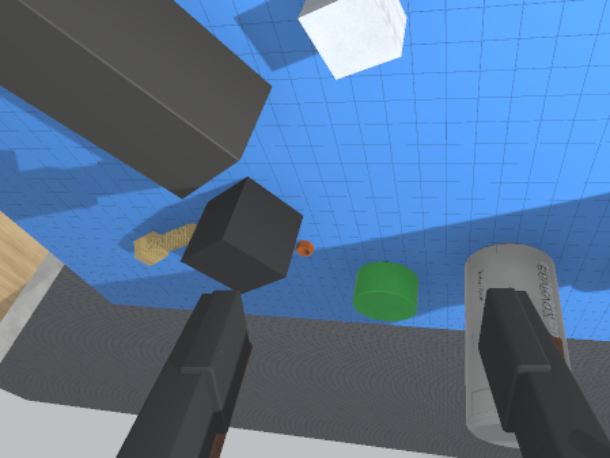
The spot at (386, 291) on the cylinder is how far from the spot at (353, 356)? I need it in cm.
220.9 centimeters
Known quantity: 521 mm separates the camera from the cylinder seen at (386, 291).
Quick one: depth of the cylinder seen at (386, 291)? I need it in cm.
52.1 centimeters
